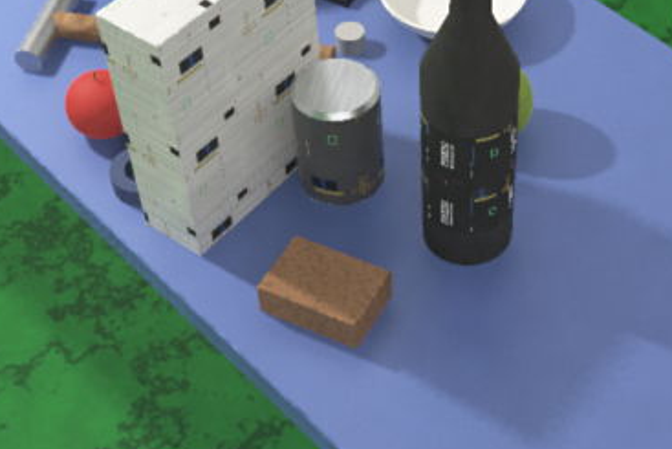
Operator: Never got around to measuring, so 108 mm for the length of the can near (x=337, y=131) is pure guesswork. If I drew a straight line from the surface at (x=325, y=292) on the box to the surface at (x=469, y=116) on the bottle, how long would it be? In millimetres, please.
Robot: 187
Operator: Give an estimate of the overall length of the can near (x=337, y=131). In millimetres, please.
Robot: 123
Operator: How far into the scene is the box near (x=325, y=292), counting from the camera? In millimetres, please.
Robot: 1068
